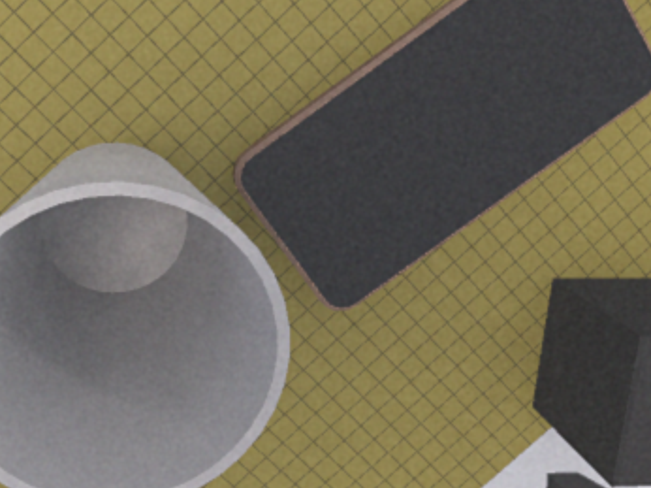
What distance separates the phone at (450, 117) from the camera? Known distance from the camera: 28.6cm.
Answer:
28.6cm
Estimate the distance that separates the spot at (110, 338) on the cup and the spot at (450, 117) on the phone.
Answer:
14.2cm
